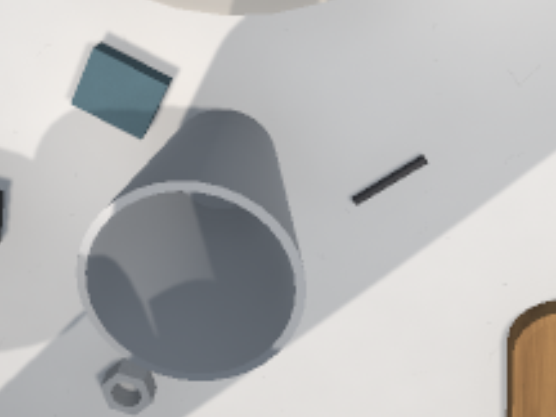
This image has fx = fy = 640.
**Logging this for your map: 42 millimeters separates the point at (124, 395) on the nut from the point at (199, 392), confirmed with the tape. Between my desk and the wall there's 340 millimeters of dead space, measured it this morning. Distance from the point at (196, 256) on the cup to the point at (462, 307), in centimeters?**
Going straight from the point at (196, 256) on the cup to the point at (462, 307) covers 13.5 centimetres.

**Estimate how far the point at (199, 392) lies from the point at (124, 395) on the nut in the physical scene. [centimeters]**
A straight line from the point at (124, 395) on the nut to the point at (199, 392) would be 4.2 centimetres long.

